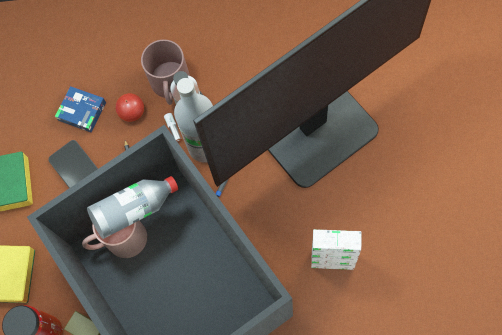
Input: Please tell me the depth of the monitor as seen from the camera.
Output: around 1.36 metres
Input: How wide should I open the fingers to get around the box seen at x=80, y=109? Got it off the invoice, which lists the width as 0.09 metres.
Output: 0.09 metres
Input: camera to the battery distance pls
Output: around 1.62 metres
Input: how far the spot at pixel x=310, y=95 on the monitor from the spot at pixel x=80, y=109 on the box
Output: around 0.55 metres
